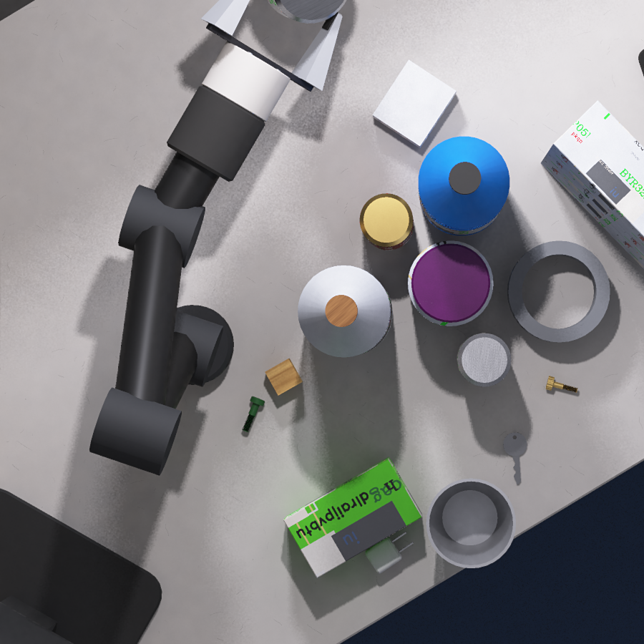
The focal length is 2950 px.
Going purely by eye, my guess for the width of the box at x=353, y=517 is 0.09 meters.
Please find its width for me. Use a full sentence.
The span of the box at x=353, y=517 from edge to edge is 0.07 meters.

